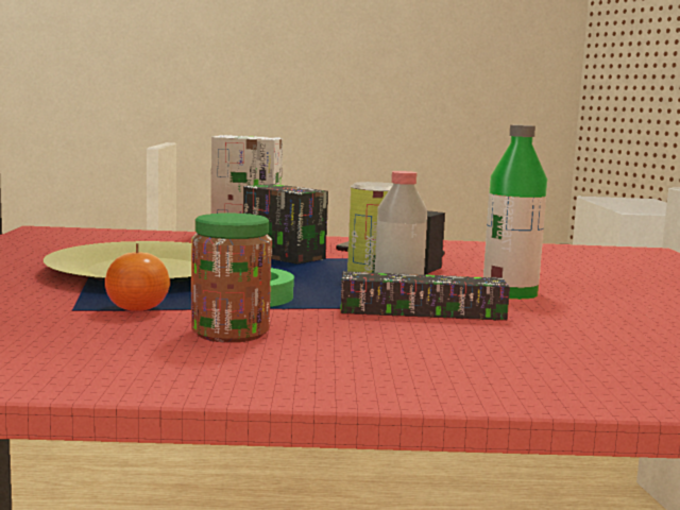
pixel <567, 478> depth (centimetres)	217.8
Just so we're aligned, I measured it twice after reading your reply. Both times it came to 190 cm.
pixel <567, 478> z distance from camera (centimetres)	190
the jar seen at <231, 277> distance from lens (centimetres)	66.8
